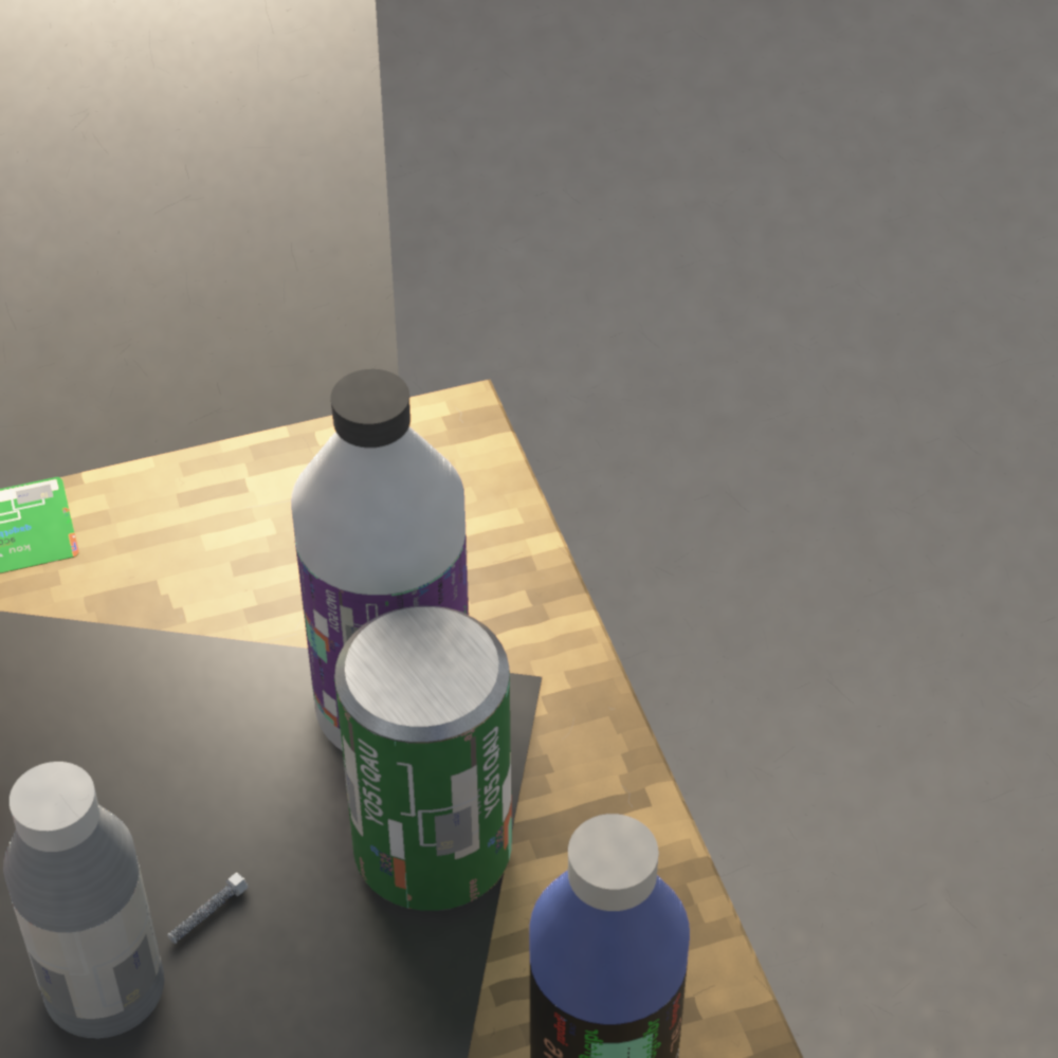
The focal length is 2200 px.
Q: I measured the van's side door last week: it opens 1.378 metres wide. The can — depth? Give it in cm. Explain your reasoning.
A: True size ≈ 6.4 cm
Edges: (344, 760), (510, 757)
Apparent size = √((510 − 344)² + (760 − 757)²) = 166 px
Depth = focal length × true size ÷ apparent size = 2200 × 6.4 ÷ 166 = 84.8 cm
